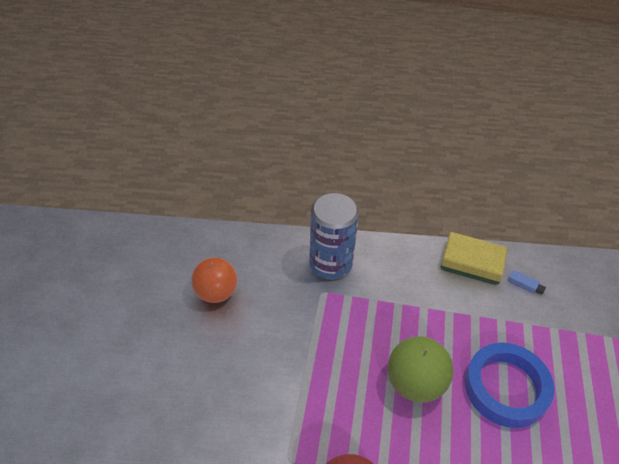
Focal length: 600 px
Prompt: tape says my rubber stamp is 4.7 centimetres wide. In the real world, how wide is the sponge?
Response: The sponge: about 6 centimetres.

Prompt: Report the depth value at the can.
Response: About 80 centimetres from the camera.

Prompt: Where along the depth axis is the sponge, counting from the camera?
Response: About 88 centimetres from the camera.

